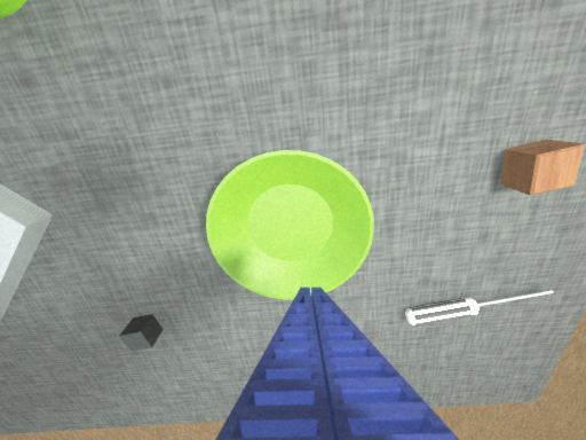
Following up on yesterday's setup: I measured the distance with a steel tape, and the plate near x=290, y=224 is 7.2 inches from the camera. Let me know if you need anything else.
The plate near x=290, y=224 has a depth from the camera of 7.2 inches.
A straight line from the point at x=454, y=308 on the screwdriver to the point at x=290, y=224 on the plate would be 6.4 inches long.
